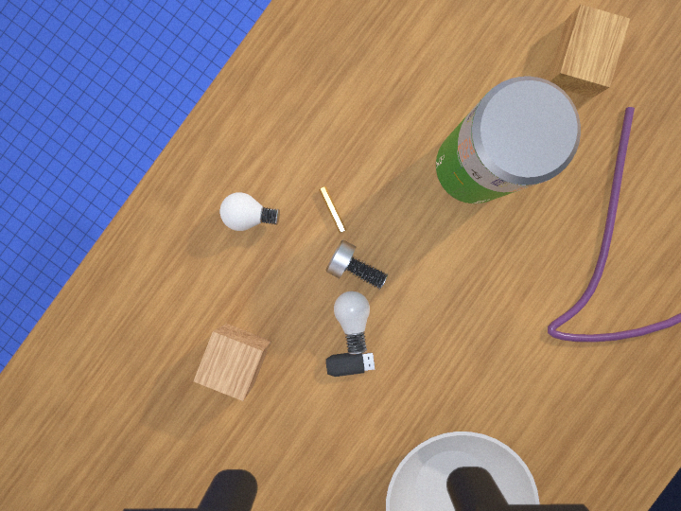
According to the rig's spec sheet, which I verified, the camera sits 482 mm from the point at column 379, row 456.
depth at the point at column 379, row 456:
482 mm
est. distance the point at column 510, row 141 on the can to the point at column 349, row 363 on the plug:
259 mm
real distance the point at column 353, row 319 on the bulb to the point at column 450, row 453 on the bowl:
175 mm
